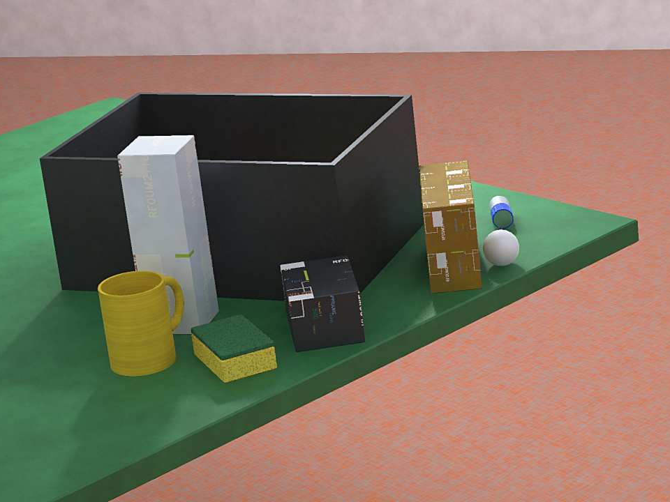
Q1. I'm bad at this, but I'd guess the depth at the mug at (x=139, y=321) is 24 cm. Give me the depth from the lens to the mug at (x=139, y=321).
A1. 219 cm.

